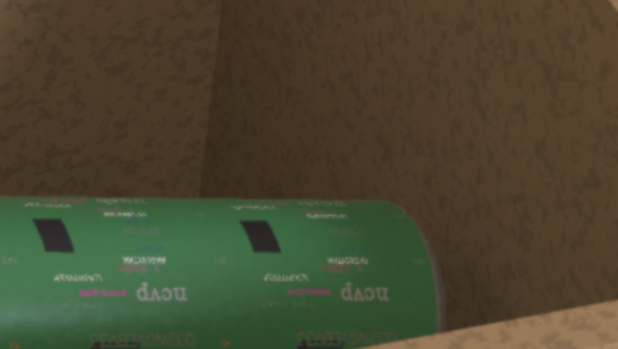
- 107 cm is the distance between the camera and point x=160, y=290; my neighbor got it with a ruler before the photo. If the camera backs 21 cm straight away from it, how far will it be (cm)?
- 128 cm.
